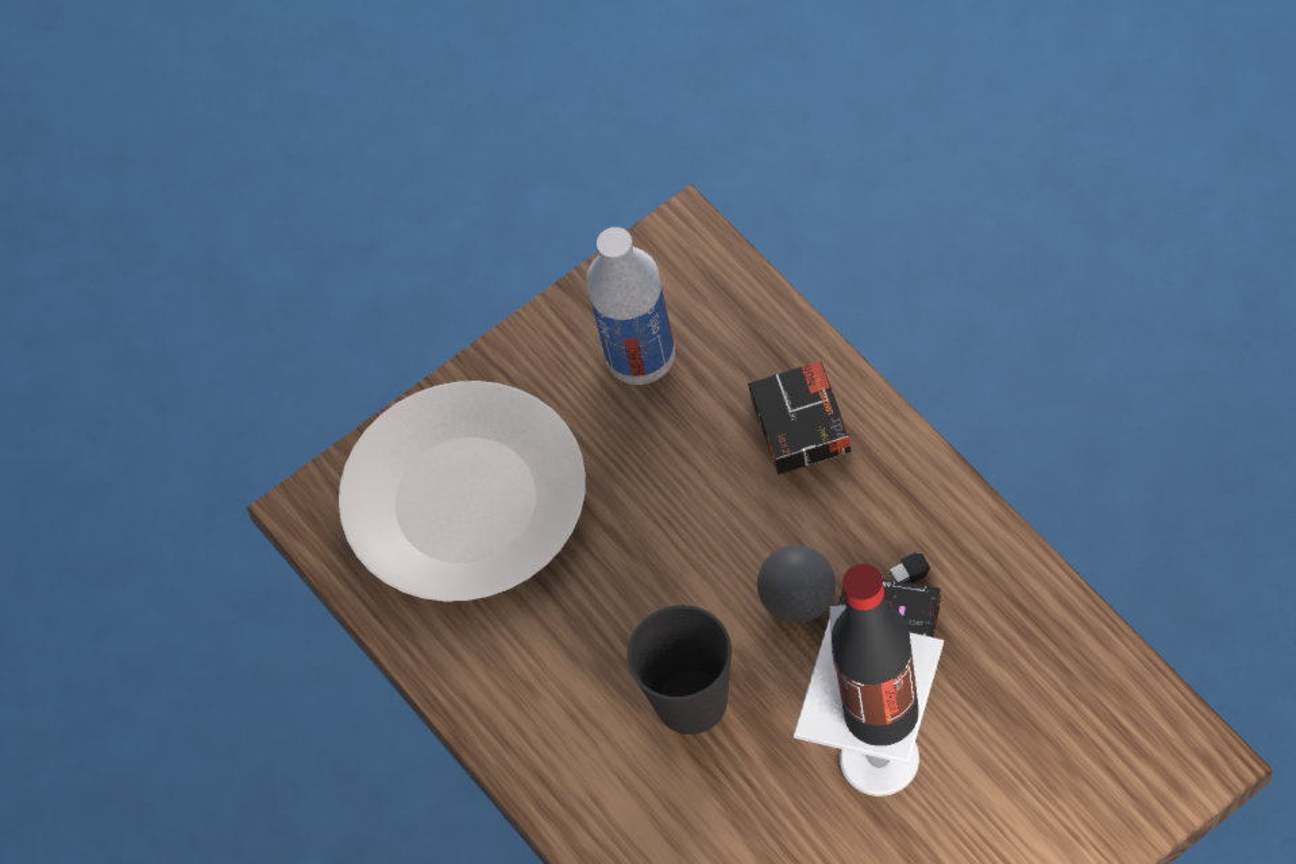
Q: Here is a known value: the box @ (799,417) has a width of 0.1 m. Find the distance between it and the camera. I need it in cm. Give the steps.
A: Real size = 10.0 cm (your figure)
Edges: (763, 430), (836, 404)
Size in the image = √((836 - 763)² + (430 - 404)²) = 77 px
Focal length ≈ 3670 px
Depth = focal length · real size / size in the image = 3670 · 10.0 / 77 = 476.6 cm
